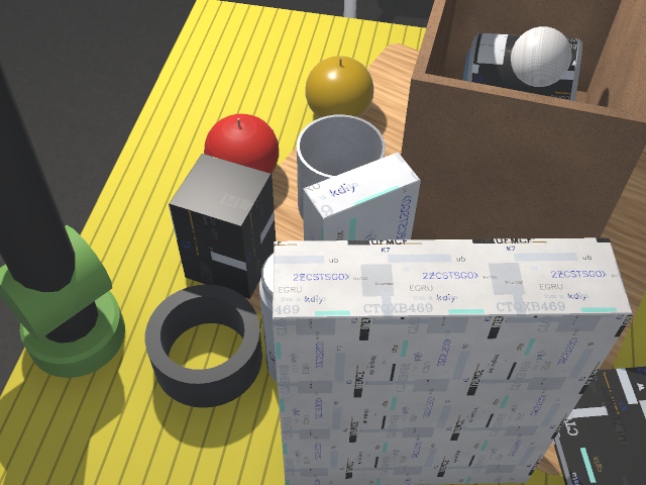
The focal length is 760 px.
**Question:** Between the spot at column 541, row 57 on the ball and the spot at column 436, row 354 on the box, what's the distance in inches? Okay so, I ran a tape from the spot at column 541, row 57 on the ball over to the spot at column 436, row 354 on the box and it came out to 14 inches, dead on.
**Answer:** According to the information above, 14 inches.

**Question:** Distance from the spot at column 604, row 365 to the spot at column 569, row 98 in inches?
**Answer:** 10 inches

